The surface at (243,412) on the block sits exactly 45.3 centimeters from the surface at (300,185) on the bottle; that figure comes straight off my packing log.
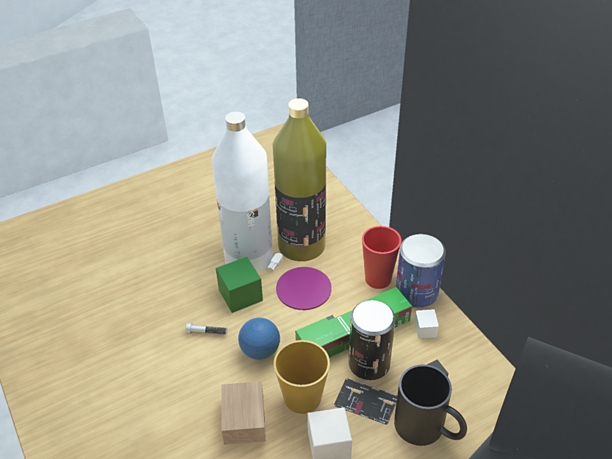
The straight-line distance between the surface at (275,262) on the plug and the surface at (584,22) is 79.4 centimeters.
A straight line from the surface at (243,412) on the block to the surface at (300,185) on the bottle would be 45.3 centimeters long.
